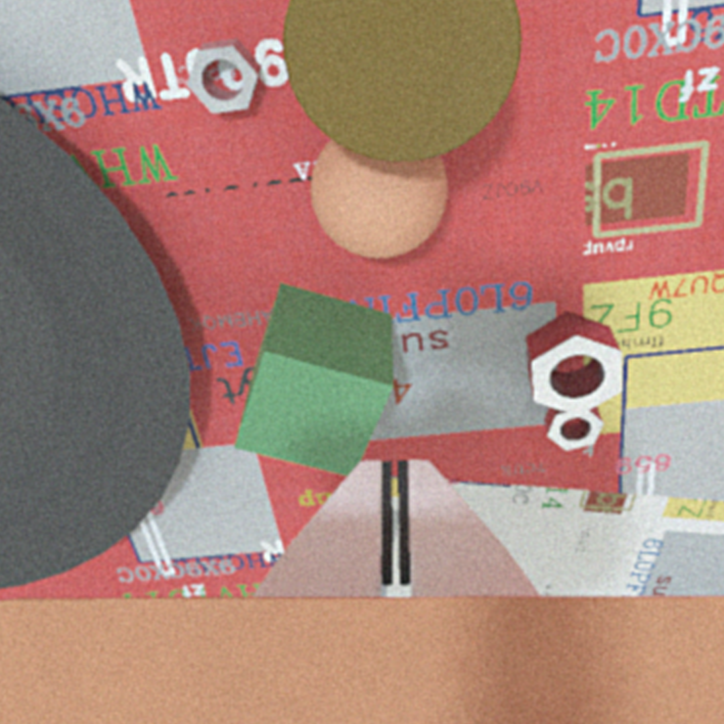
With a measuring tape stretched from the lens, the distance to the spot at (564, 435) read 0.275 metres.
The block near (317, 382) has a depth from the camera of 0.225 metres.
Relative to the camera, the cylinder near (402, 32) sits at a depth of 0.153 metres.
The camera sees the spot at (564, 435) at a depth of 0.275 metres.
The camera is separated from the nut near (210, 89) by 0.208 metres.
